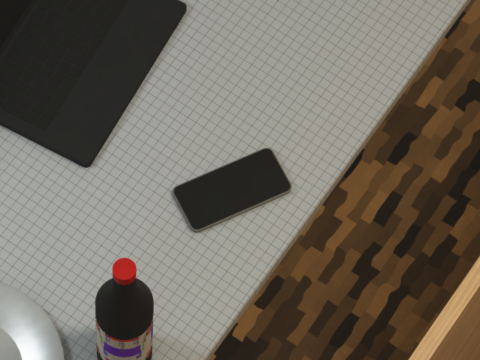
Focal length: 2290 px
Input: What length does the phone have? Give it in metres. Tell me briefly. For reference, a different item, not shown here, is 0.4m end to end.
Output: 0.16m, roughly.
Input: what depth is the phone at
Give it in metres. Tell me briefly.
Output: 3.24m from the camera.
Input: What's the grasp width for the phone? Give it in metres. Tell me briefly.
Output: About 0.08m.
